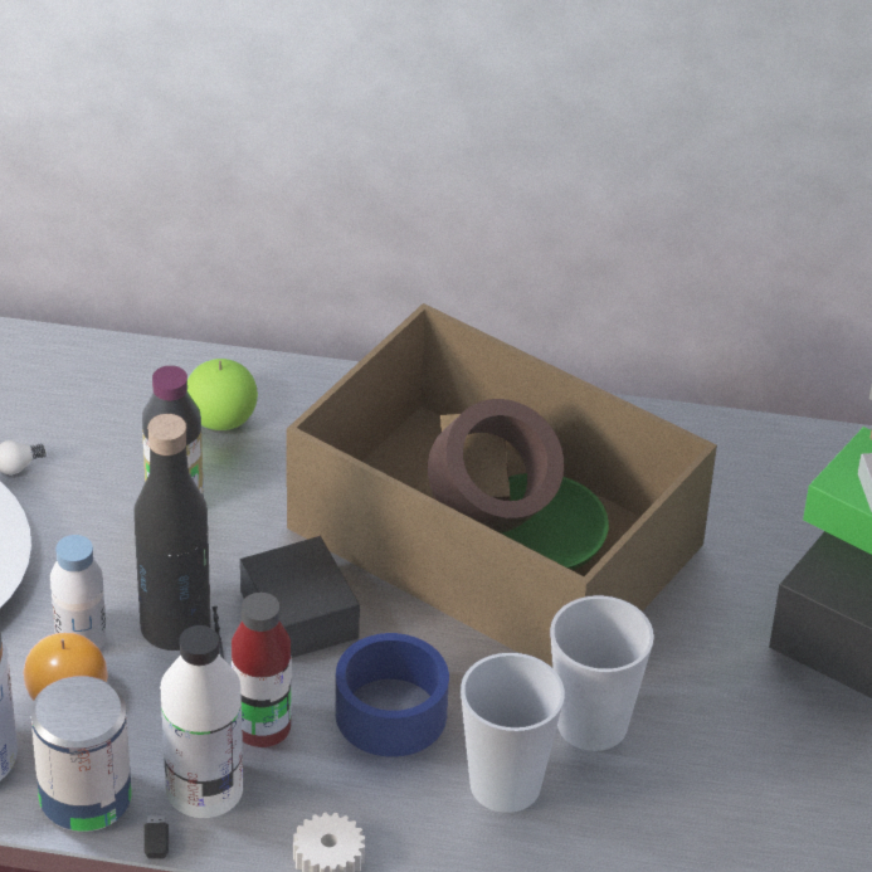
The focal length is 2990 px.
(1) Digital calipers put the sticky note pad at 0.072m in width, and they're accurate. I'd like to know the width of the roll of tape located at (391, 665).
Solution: I'd estimate 0.09m.
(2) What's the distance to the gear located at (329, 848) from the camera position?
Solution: 2.33m from the camera.
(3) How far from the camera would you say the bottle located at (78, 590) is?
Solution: Roughly 2.45m.
